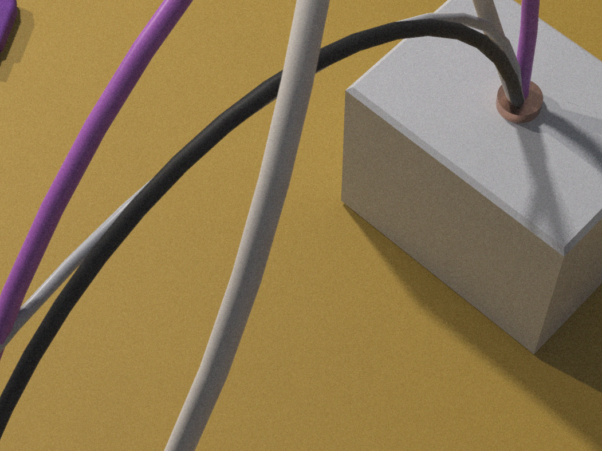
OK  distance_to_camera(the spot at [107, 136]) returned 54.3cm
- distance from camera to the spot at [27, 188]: 53.2cm
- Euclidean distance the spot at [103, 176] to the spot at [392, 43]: 12.2cm
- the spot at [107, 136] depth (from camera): 54.3cm
